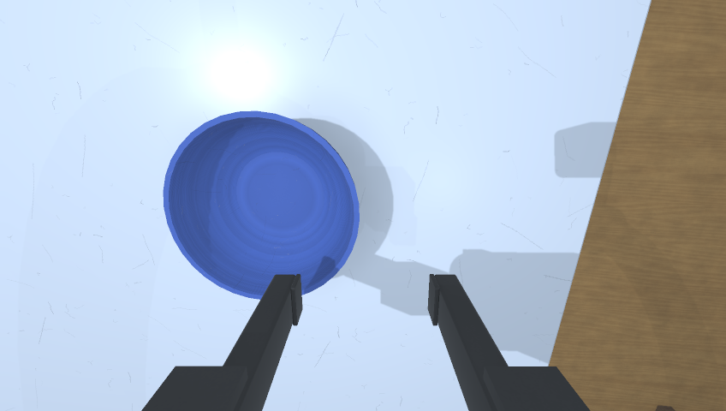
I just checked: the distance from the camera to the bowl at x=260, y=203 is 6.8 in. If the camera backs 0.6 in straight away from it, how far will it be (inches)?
7.4 in
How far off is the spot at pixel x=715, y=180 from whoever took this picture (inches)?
about 31.8 in
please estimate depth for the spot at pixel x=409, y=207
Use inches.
about 6.8 in
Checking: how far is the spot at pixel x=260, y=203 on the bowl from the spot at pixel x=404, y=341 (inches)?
about 4.6 in
